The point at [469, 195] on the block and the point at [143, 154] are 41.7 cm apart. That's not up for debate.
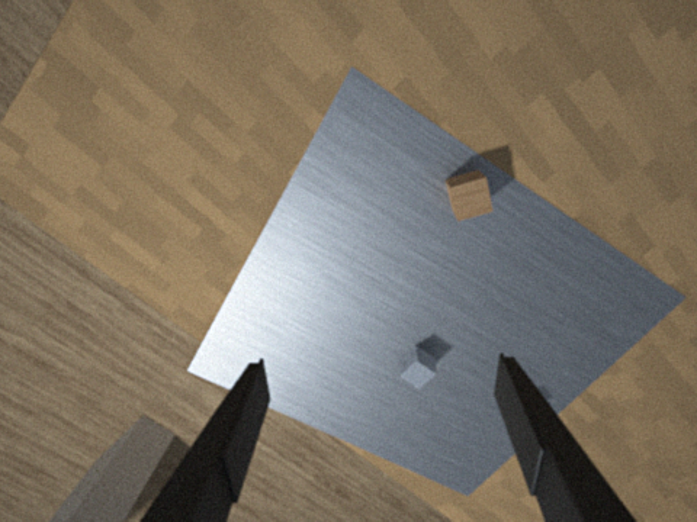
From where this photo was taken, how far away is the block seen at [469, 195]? 47 cm.
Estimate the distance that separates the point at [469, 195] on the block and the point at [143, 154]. 41.7 cm.
